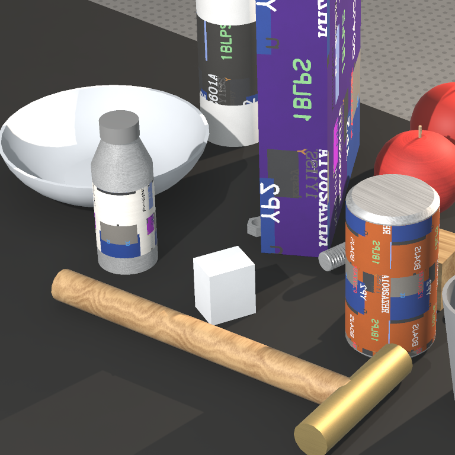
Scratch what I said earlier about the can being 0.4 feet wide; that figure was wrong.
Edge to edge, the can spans 0.2 feet.
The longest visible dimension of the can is 0.4 feet.
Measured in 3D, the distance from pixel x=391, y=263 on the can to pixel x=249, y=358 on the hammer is 0.4 feet.
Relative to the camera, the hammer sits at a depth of 4.5 feet.
